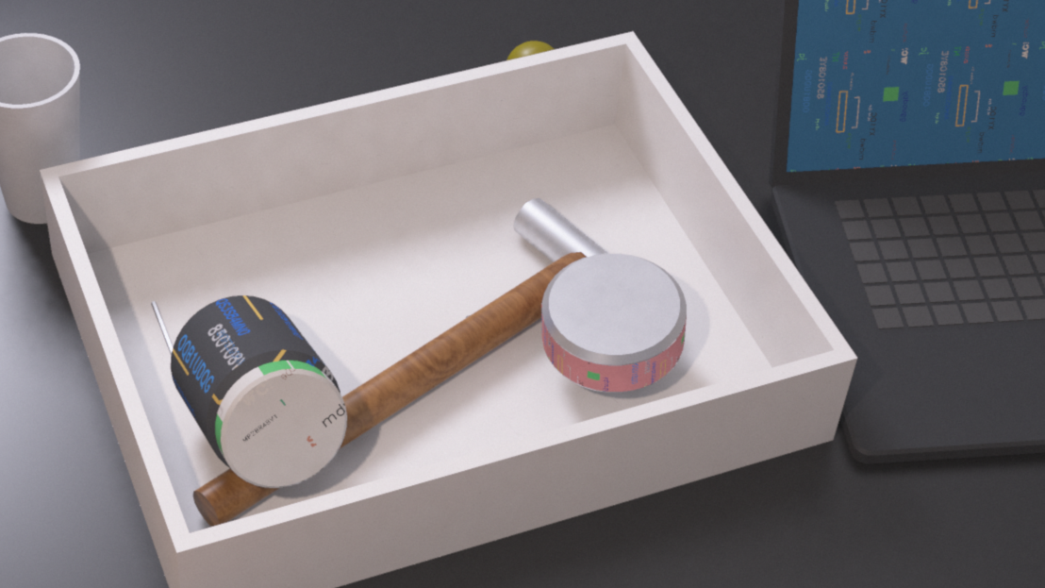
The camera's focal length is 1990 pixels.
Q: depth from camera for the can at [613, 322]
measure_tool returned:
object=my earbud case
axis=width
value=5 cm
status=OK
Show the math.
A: Physical span ≈ 8.3 cm
Opposite edges: (542, 322), (685, 322)
Span in the image = 685 − 542 = 143 px
Depth = focal length × physical span ÷ span in the image = 1990 × 8.3 ÷ 143 = 115.5 cm
